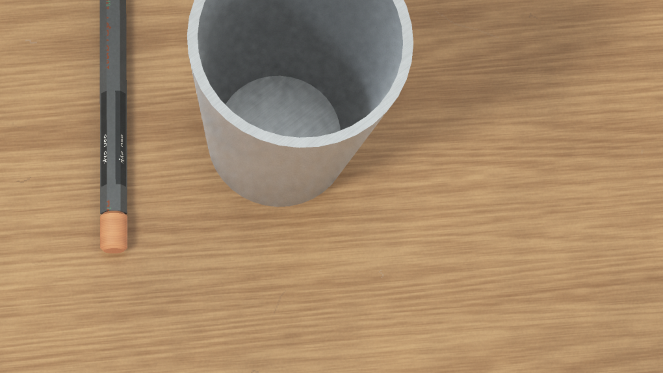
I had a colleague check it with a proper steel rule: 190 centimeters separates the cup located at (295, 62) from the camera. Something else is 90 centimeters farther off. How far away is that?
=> 280 centimeters.
